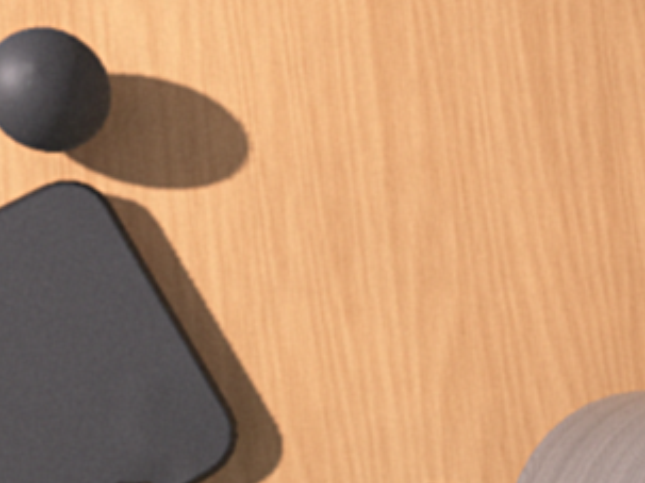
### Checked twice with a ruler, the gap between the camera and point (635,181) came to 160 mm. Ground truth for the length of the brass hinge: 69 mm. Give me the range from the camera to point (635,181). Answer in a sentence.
The distance between the lens and point (635,181) is 160 mm.

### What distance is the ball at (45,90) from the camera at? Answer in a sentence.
Seen from the camera, the ball at (45,90) lies at a depth of 129 mm.

